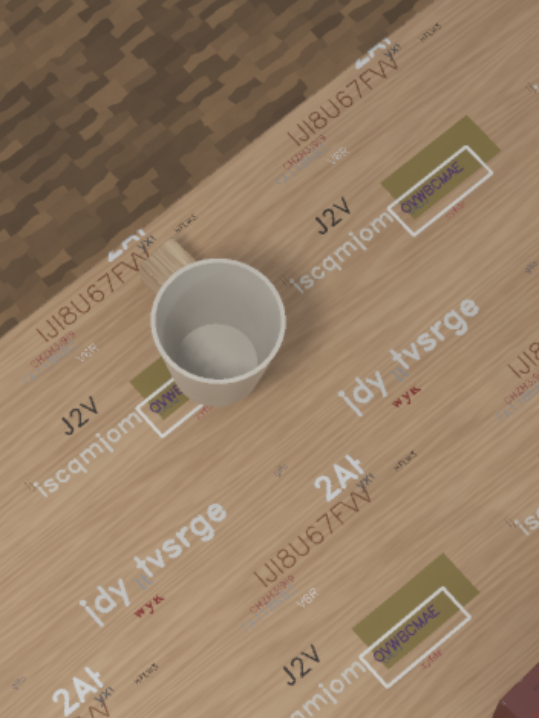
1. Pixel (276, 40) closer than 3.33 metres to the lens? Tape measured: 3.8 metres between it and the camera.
no
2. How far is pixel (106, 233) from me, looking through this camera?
That's 3.69 metres.
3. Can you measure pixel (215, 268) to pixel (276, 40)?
I get 1.52 metres.
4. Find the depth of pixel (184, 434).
The camera is 2.37 metres from pixel (184, 434).
